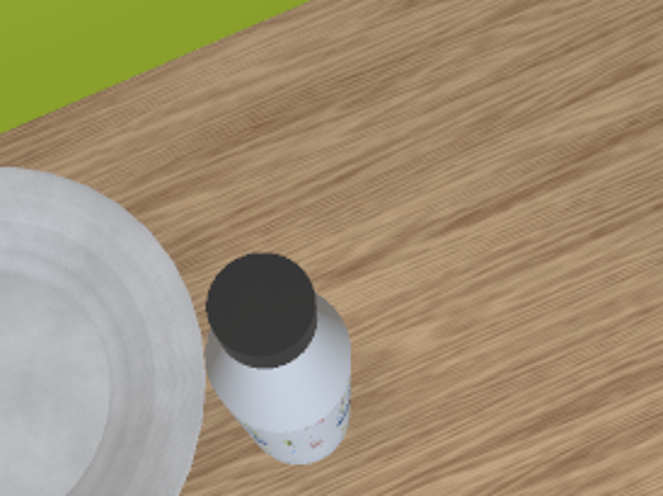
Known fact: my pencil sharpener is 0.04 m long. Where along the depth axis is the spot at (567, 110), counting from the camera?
About 0.4 m.

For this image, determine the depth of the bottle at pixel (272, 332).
About 0.18 m.

